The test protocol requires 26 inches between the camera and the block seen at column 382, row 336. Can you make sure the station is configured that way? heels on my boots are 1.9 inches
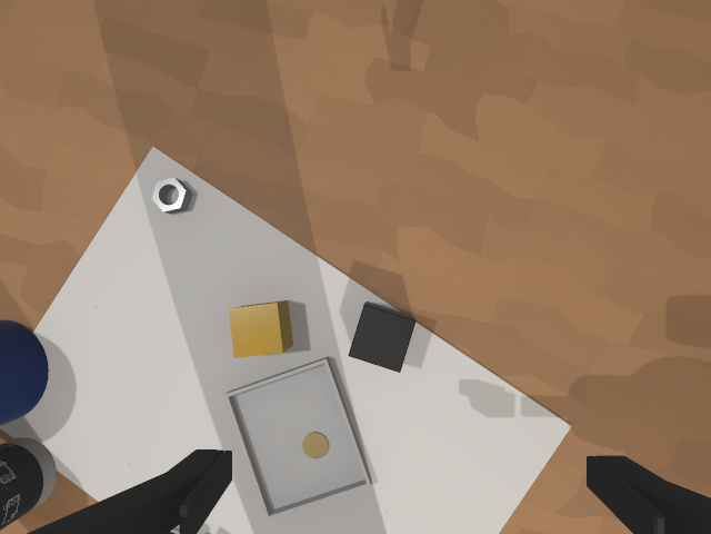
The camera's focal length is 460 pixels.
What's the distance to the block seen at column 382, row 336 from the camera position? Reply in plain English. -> The block seen at column 382, row 336 is at a depth of 13 inches.
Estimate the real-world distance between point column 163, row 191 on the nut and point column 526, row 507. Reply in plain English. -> The distance from point column 163, row 191 on the nut to point column 526, row 507 is 15.3 inches.
